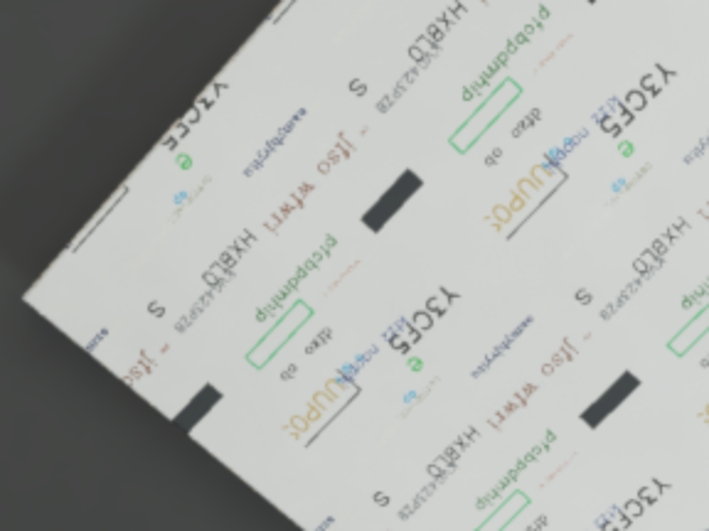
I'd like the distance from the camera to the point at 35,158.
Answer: 361 mm
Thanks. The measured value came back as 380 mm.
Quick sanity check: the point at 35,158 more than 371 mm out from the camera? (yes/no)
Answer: yes
